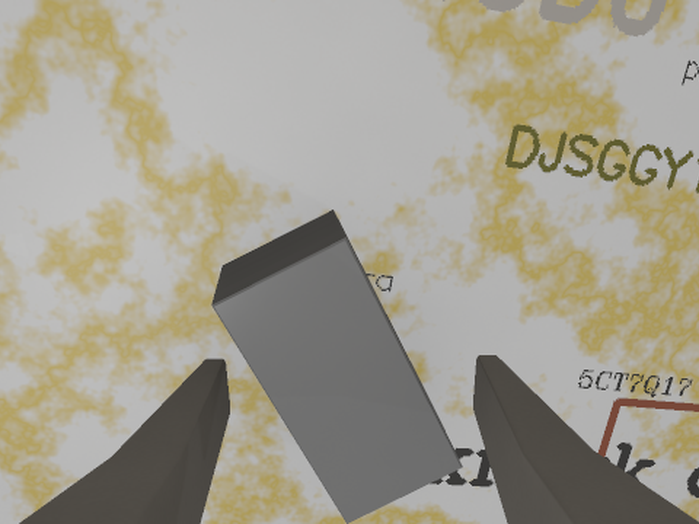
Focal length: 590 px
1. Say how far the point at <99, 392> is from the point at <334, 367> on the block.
approx. 6.9 cm
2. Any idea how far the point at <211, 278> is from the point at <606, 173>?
approx. 10.6 cm
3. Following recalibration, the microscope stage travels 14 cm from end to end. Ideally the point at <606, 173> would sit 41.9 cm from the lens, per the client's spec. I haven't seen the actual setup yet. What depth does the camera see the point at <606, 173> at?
approx. 15.6 cm
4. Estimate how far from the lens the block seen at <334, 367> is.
approx. 13.1 cm
